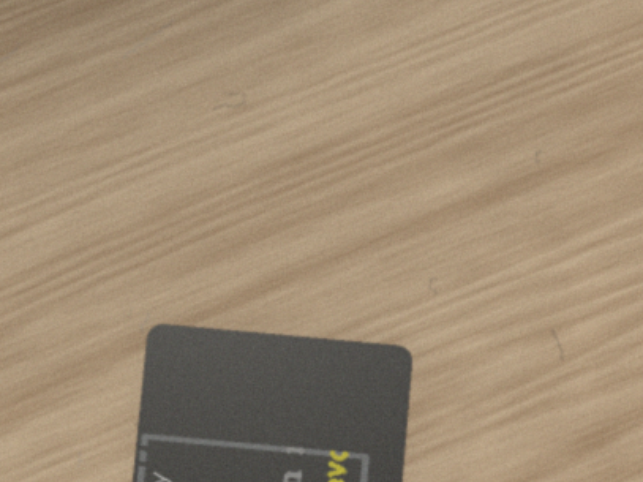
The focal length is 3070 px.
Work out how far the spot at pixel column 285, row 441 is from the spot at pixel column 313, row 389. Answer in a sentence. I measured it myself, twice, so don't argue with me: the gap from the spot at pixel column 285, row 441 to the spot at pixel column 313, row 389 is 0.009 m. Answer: It's 0.009 m, as stated.
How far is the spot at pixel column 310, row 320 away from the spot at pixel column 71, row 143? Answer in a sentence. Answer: It comes to 0.046 m.
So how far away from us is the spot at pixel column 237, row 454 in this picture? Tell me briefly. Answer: 0.459 m from the camera.
